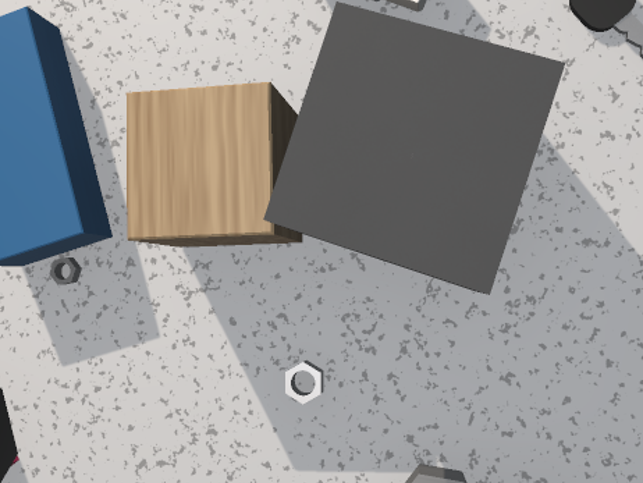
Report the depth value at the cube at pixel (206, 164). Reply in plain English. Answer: I'd say 213 mm.
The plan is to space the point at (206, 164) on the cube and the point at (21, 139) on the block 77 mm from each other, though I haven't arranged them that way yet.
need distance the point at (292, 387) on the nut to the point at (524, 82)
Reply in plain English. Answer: ~131 mm
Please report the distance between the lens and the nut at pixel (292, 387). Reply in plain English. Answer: The camera is 247 mm from the nut at pixel (292, 387).
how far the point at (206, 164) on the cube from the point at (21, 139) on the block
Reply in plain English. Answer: Estimated: 83 mm.
